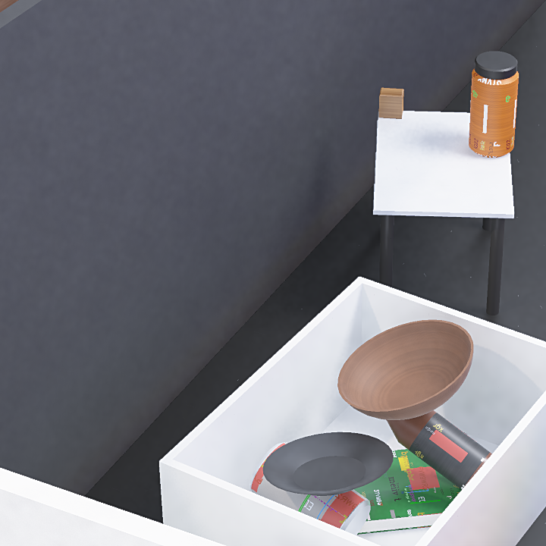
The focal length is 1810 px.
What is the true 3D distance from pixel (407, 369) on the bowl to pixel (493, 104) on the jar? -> 44 centimeters
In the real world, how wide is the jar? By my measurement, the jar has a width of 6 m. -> I think there's been a mix-up: it looks like 6 centimeters, not 6 m.
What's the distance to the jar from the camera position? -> 235 centimeters
